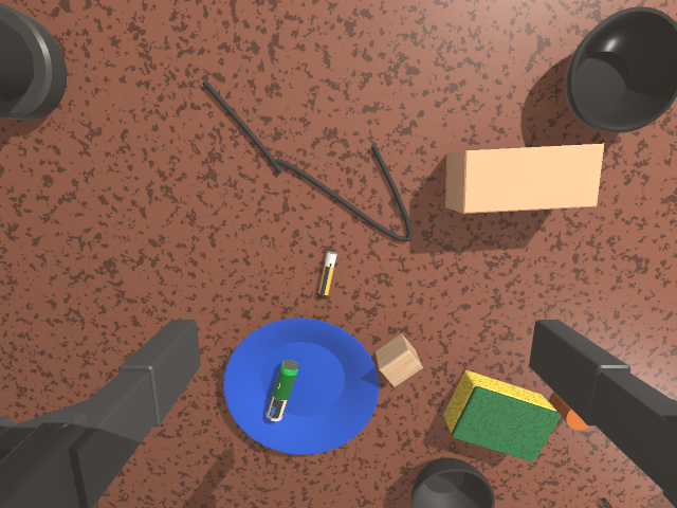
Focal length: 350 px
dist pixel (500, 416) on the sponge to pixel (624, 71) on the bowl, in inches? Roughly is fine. 14 inches
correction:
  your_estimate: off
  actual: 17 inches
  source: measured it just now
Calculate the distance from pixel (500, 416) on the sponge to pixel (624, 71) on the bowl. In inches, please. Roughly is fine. 17 inches
